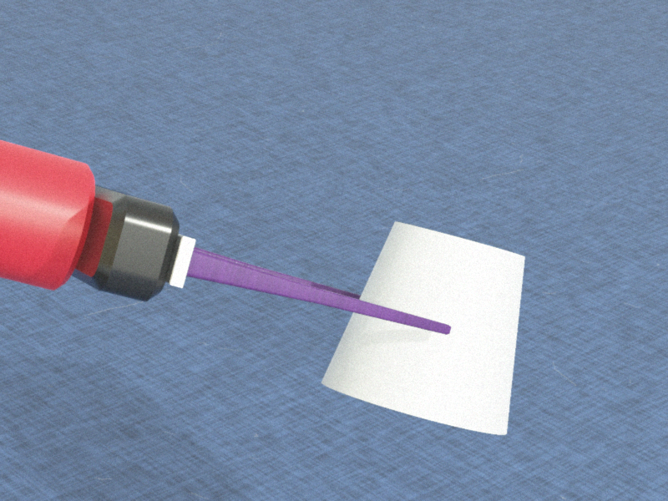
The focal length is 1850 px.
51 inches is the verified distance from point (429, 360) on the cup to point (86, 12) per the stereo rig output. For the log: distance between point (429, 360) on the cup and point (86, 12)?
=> 51 inches.
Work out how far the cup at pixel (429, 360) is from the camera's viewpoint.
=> ~40.2 inches.
